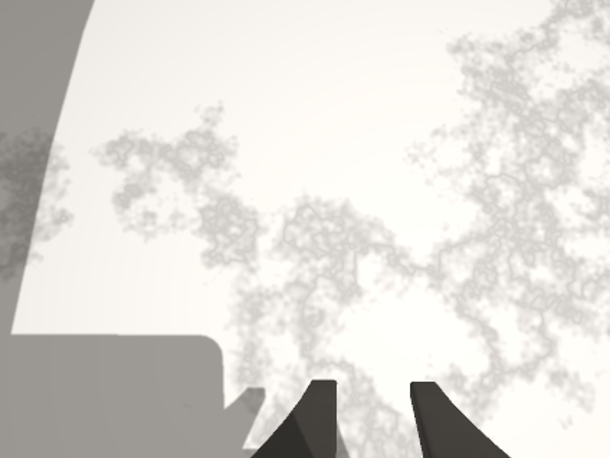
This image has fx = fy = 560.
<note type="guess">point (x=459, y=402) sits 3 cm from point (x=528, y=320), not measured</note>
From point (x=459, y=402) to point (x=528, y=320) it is 5.3 cm.
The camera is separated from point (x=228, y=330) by 26.9 cm.
